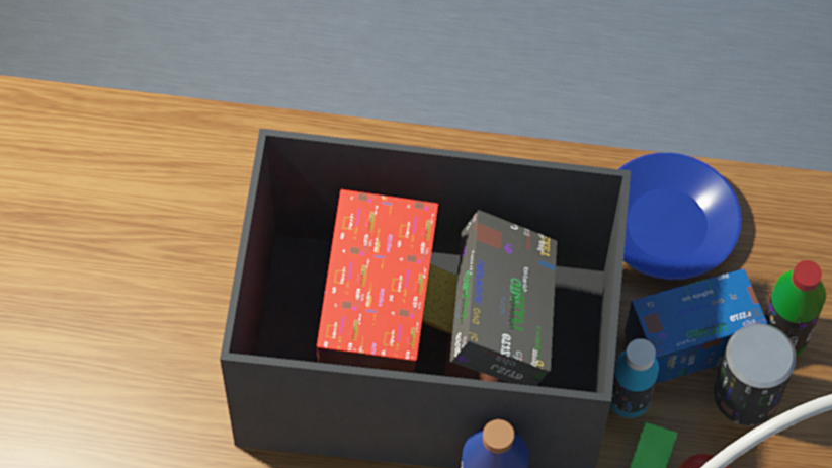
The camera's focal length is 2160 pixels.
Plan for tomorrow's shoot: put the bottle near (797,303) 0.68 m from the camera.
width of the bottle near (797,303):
0.05 m
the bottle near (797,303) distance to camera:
2.28 m
